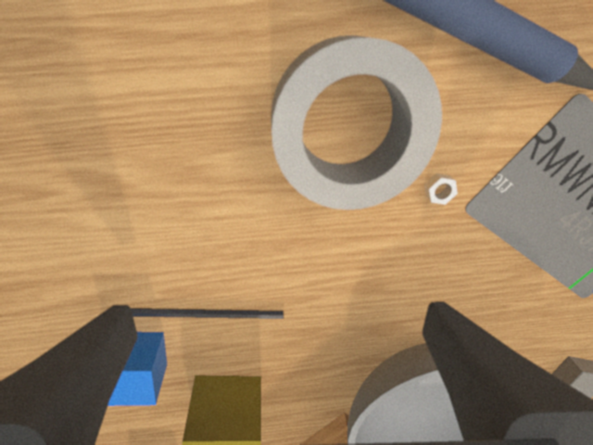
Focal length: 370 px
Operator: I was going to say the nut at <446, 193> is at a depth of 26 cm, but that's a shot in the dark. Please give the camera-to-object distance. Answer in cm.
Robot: 13.6 cm.
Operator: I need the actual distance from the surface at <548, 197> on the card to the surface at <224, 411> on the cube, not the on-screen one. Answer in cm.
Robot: 16.1 cm.
